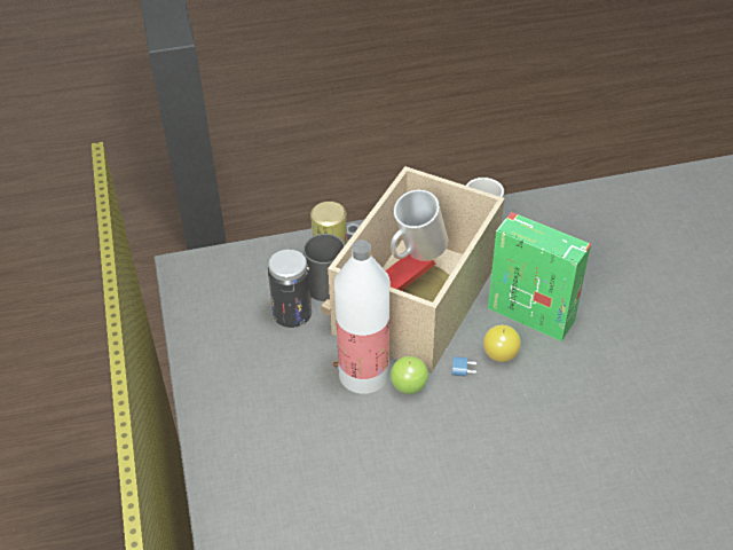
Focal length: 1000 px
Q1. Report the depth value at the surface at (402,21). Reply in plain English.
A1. The surface at (402,21) is at a depth of 4.2 m.

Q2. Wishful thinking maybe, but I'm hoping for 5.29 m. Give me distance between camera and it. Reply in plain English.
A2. Seen from the camera, the surface at (402,21) lies at a depth of 4.2 m.

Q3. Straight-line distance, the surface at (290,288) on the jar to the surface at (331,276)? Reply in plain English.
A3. The straight-line distance between the surface at (290,288) on the jar and the surface at (331,276) is 0.09 m.

